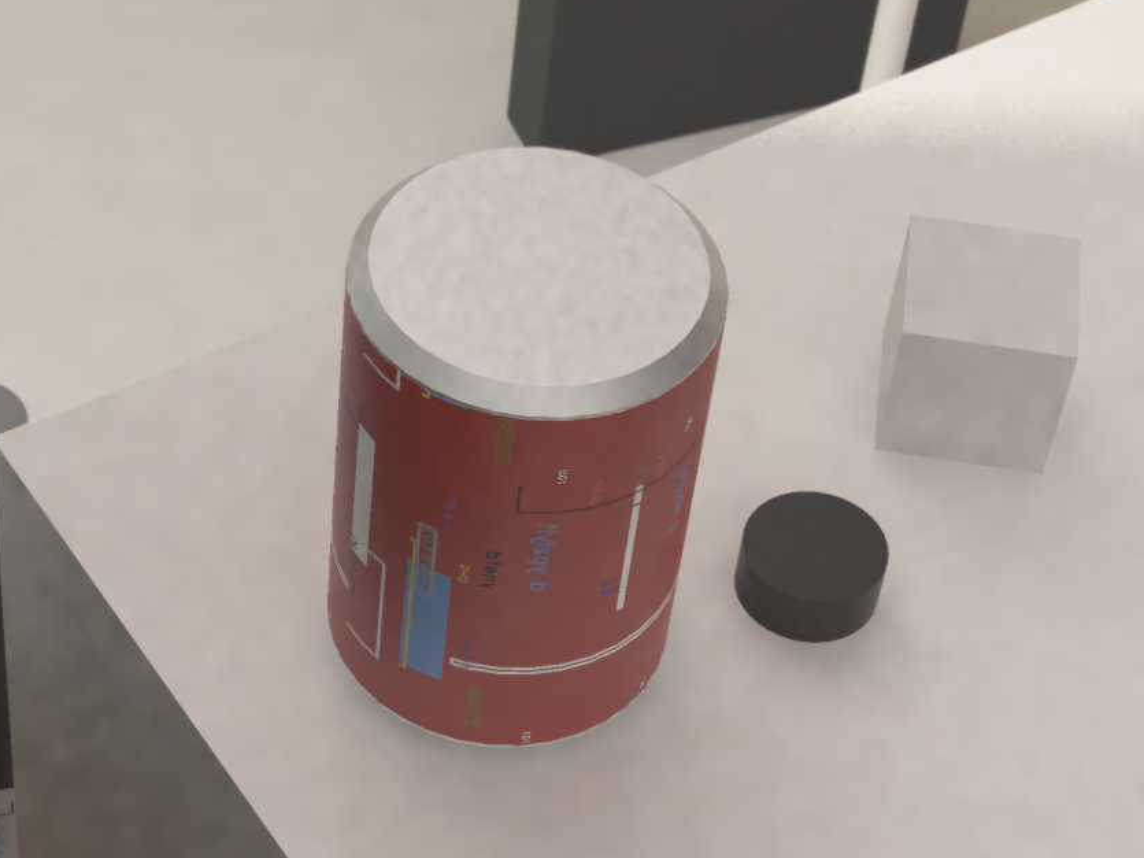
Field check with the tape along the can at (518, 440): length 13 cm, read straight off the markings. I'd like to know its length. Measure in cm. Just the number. 13
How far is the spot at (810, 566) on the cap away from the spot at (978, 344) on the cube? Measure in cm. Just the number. 6.6
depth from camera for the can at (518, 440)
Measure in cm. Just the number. 61.5
